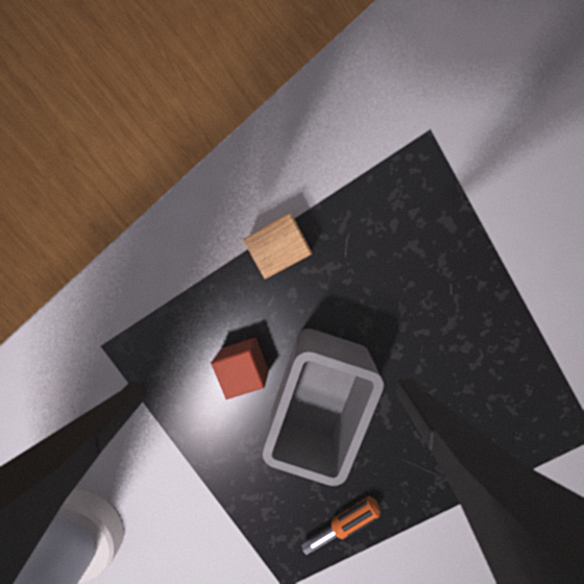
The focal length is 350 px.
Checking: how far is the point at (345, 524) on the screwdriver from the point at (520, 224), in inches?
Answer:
11.7 in
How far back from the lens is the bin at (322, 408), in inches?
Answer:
12.1 in
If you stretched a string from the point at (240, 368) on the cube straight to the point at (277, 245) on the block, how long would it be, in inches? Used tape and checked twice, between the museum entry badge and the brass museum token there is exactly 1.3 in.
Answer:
4 in
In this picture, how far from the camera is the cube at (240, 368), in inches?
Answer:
10.7 in
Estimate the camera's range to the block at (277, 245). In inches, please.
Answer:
10.1 in
